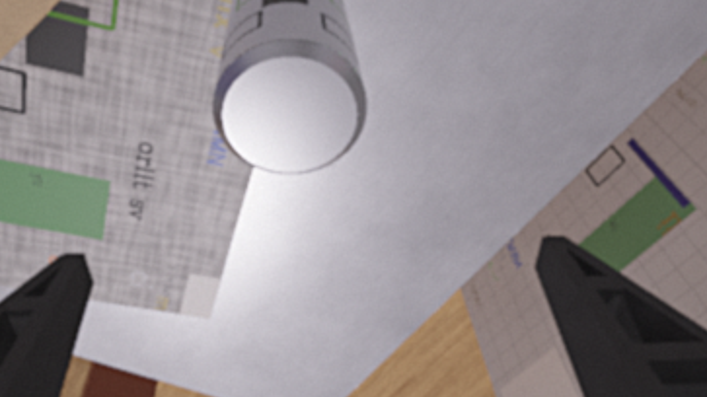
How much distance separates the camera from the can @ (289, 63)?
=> 182 millimetres
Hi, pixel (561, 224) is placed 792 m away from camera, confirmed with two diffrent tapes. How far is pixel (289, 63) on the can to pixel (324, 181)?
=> 203 millimetres
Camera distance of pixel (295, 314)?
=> 461 millimetres
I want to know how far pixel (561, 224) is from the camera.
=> 792 m can't be right. It looks like about 792 millimetres.
